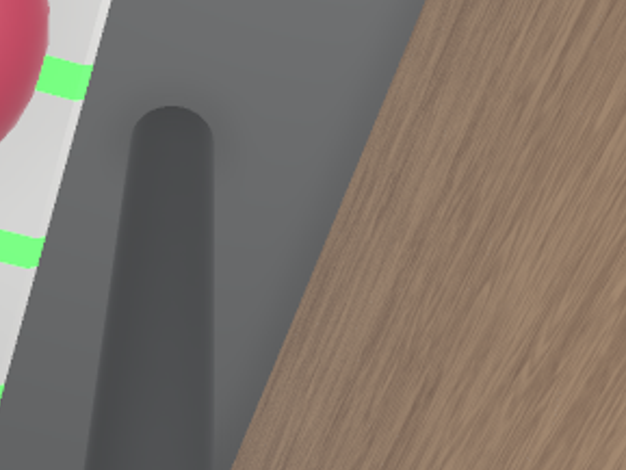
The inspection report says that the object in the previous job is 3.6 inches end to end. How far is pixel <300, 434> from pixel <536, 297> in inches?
Between pixel <300, 434> and pixel <536, 297>, the distance is 19.6 inches.
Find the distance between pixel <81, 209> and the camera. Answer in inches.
The depth of pixel <81, 209> is 48 inches.
